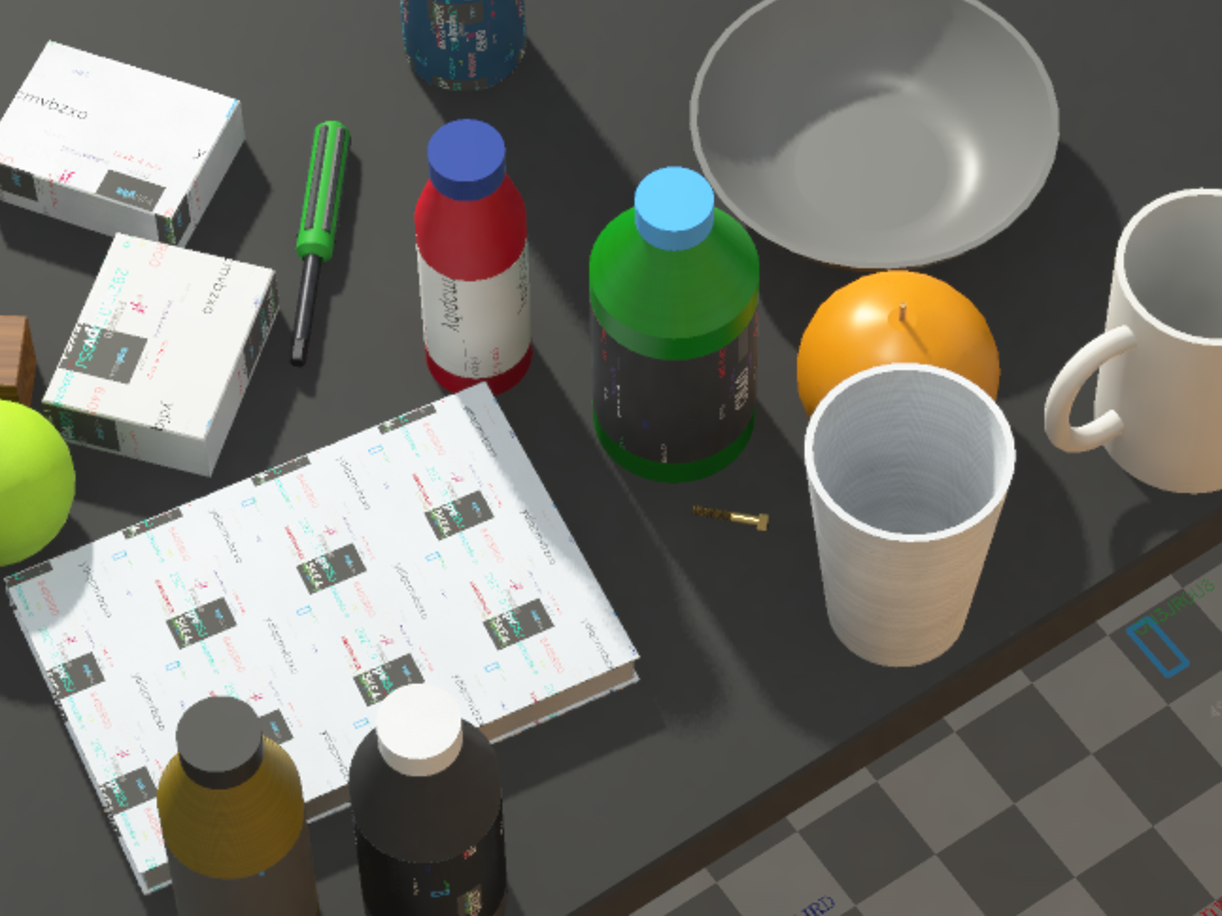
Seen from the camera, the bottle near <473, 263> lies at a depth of 1.7 meters.
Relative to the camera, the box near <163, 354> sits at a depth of 1.7 meters.
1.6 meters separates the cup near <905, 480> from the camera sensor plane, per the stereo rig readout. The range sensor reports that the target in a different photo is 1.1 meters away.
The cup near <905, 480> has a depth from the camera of 1.6 meters.
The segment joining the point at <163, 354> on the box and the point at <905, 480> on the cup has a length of 0.3 meters.
